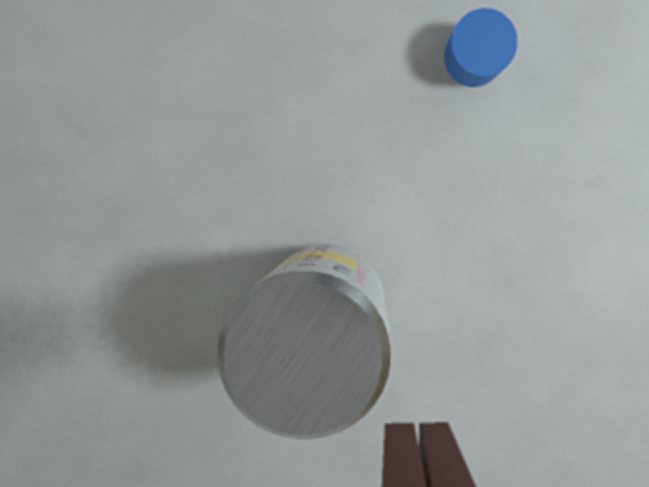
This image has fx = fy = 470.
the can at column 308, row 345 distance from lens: 19.9 centimetres
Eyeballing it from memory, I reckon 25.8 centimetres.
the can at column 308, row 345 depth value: 19.9 centimetres
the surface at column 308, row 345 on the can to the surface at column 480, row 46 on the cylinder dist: 18.9 centimetres
